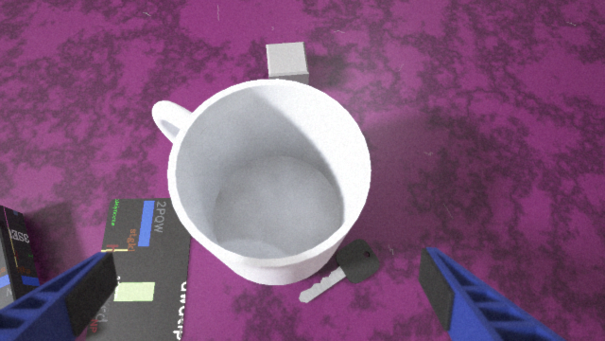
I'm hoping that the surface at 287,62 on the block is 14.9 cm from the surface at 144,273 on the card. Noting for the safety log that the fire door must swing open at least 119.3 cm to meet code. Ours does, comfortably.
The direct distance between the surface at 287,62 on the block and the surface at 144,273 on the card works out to 16.4 cm.
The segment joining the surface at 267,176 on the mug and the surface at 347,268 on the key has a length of 7.8 cm.
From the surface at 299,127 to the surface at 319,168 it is 4.3 cm.
